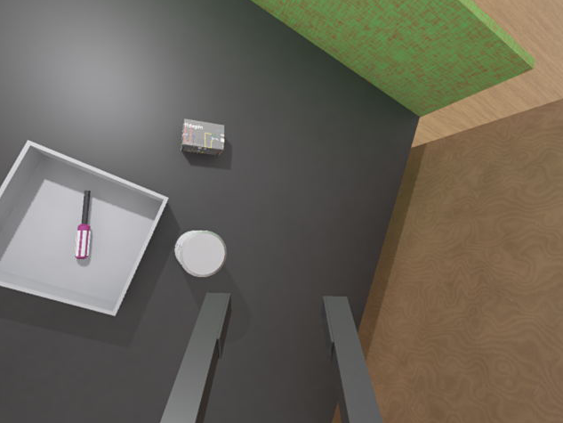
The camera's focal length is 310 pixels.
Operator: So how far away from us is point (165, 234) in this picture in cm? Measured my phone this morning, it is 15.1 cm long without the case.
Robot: 53.1
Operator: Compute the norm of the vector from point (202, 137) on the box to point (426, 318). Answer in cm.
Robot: 59.4
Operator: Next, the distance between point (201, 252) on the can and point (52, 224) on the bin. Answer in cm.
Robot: 24.1
